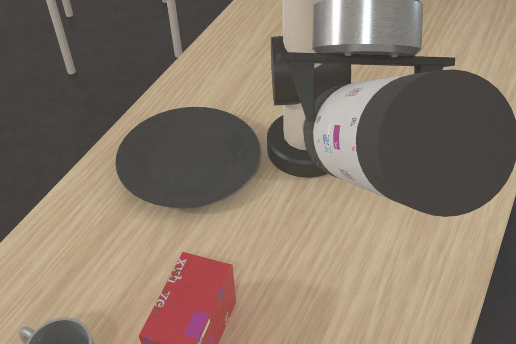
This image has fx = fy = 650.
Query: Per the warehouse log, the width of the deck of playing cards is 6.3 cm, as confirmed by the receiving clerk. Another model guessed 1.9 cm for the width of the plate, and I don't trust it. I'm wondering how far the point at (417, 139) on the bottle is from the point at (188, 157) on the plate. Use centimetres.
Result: 68.9
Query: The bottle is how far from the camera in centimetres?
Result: 33.2
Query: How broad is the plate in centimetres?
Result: 21.7
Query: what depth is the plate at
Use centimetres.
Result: 99.5
